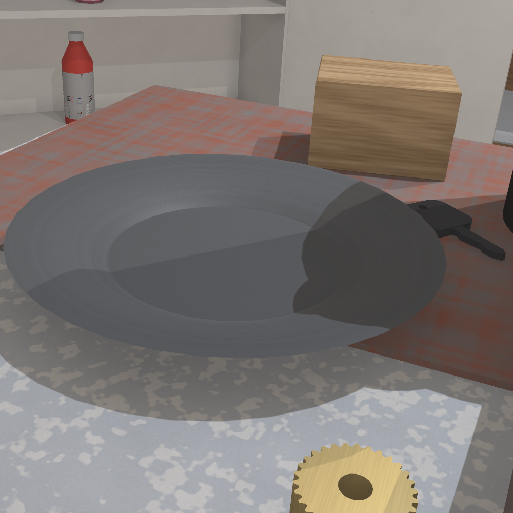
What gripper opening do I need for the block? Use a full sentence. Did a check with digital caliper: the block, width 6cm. Measured across, the block comes to 6cm.
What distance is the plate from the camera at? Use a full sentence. Relative to the camera, the plate sits at a depth of 24cm.
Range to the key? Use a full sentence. The camera is separated from the key by 27cm.
